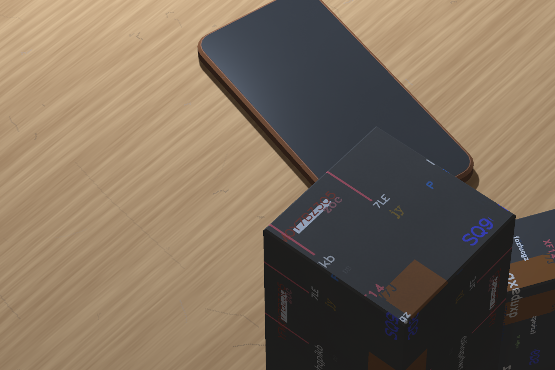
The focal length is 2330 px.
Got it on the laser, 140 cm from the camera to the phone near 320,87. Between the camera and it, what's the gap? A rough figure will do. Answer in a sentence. The camera depth at the phone near 320,87 is 140 cm.
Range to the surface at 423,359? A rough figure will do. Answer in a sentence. Seen from the camera, the surface at 423,359 lies at a depth of 105 cm.
